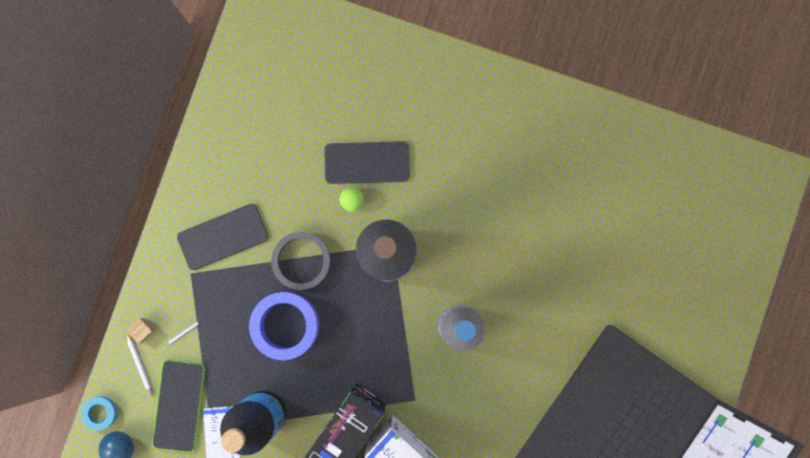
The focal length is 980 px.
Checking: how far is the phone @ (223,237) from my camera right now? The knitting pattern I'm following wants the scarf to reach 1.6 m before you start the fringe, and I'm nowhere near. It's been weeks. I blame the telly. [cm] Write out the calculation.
Actual span ≈ 6.6 cm
Endpoints: (215, 218), (229, 255)
Span in the image = √((229 − 215)² + (255 − 218)²) = 40 px
Distance from the camera = focal length × actual span ÷ span in the image = 980 × 6.6 ÷ 40 = 161.7 cm
